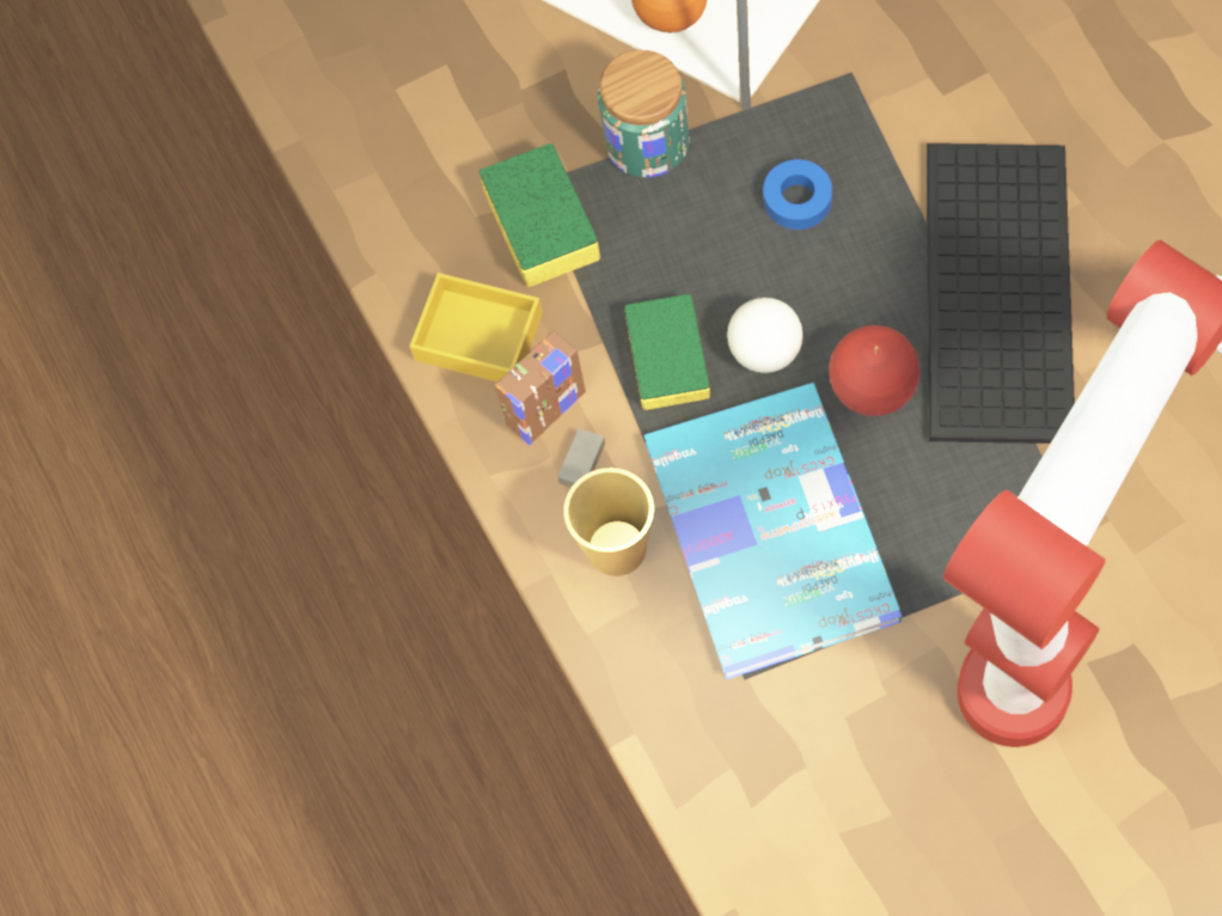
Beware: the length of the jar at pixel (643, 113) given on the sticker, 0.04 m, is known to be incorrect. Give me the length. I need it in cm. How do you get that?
Distance ≈ 198.8 cm
Opposite edges: (636, 51), (651, 175)
Size in the image = √((651 − 636)² + (175 − 51)²) = 125 px
Focal length ≈ 2170 px
Physical size = distance × size in the image ÷ focal length = 198.8 × 125 ÷ 2170 = 11.5 cm
